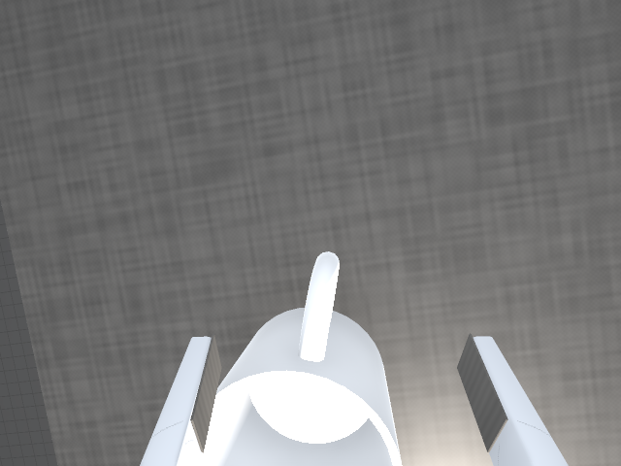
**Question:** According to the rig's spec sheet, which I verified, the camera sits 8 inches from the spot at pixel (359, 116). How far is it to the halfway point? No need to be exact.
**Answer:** 4 inches

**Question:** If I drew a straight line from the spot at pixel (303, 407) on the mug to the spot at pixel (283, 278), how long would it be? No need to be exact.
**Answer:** 3 inches

